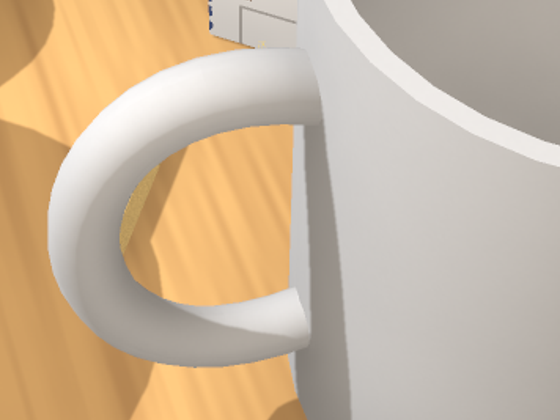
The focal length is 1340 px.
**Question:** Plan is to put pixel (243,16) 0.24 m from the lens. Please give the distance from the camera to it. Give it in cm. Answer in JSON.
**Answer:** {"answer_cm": 28}

